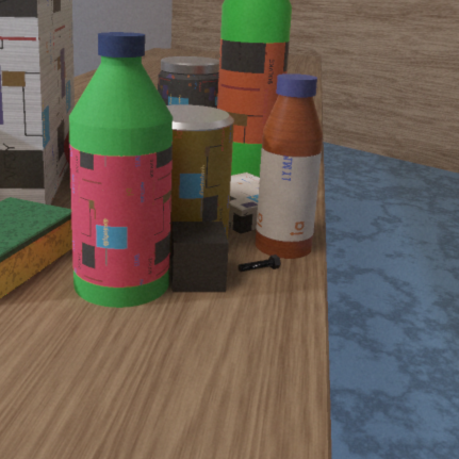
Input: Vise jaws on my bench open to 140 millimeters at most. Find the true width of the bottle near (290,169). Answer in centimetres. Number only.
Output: 4.4
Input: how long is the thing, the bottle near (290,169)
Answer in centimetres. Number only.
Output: 14.4
